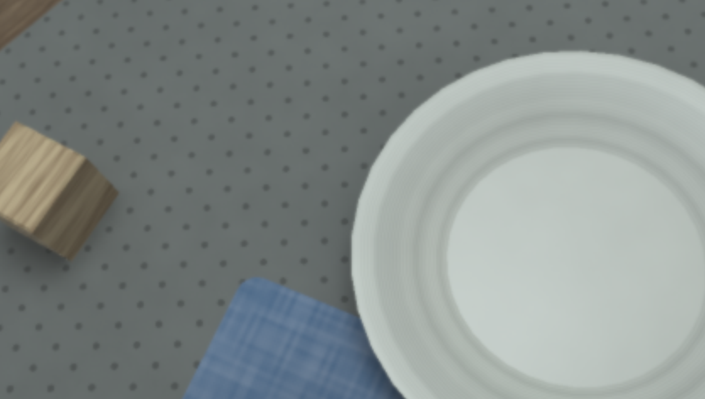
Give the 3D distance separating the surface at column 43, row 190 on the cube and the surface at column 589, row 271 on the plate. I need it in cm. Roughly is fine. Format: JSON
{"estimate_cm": 25}
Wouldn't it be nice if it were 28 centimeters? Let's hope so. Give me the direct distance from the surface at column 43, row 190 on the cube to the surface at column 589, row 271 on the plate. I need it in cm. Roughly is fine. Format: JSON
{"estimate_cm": 25}
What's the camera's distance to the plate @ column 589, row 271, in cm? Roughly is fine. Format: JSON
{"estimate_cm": 32}
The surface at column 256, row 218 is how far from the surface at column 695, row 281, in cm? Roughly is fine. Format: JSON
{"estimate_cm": 20}
